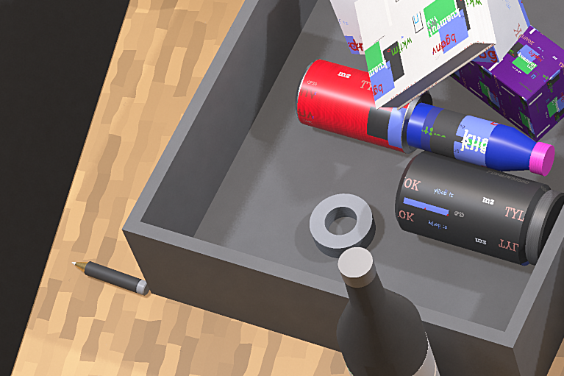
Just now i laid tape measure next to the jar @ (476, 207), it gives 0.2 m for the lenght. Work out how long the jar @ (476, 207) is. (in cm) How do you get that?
Physical size: about 20.0 cm (your figure)
So the length is 20.0 cm.
